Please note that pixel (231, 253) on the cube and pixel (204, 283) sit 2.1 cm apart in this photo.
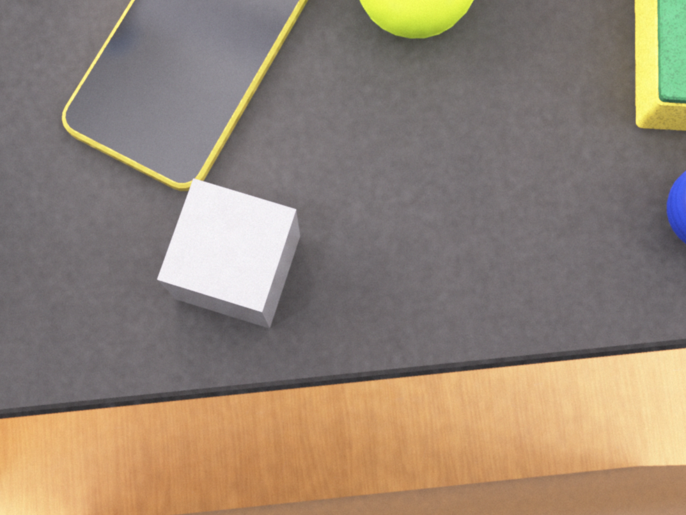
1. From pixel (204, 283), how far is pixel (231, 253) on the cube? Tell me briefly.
Using the given value, 2.1 cm.
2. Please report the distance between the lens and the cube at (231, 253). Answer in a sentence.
That's 49.4 cm.
